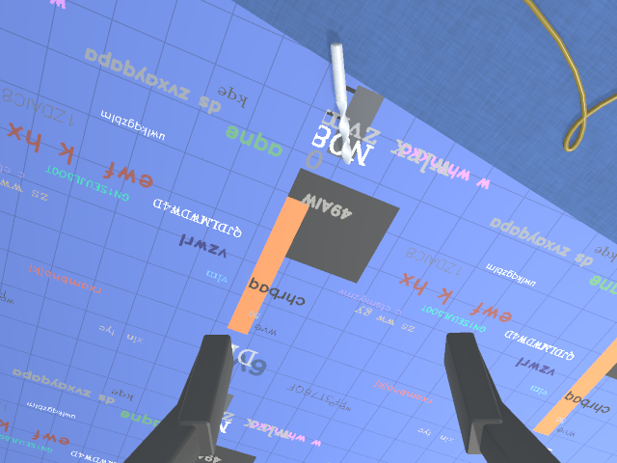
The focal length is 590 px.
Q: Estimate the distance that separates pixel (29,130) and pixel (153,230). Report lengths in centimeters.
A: 11.4 centimetres
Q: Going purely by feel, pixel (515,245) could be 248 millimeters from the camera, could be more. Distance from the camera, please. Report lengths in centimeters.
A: 46.7 centimetres
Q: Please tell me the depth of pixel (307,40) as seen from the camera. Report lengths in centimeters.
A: 39.1 centimetres
